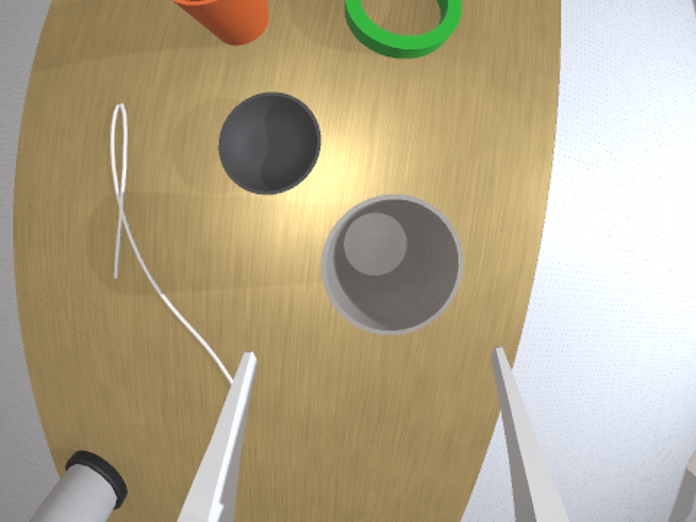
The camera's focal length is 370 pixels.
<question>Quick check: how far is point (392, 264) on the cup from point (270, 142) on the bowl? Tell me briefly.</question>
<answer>About 14.7 centimetres, straight-line.</answer>
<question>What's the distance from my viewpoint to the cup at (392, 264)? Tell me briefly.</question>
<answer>Around 32.1 centimetres.</answer>
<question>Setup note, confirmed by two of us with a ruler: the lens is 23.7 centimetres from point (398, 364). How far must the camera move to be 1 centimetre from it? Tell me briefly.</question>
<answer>Going by the figure you gave, it's 22.7 centimetres.</answer>
